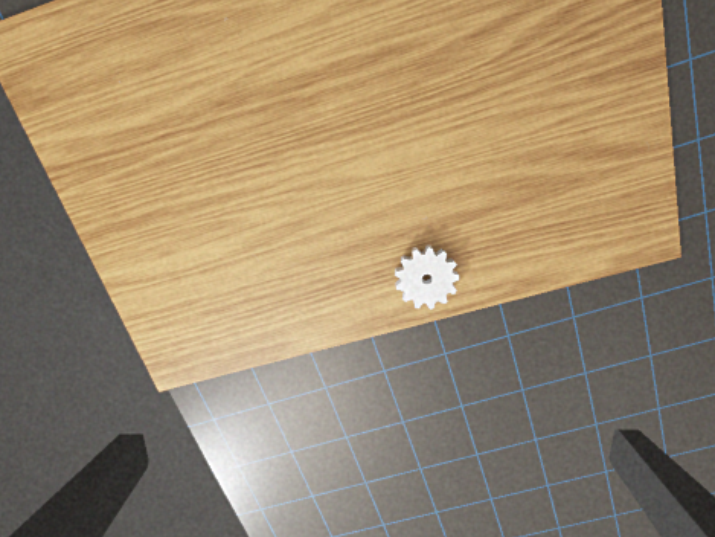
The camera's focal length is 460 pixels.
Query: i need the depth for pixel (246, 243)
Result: 36.5 centimetres
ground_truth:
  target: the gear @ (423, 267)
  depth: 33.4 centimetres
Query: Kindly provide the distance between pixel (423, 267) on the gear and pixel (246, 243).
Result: 13.3 centimetres
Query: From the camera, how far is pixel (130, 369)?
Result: 128.4 centimetres
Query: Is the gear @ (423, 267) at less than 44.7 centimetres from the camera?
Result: Yes
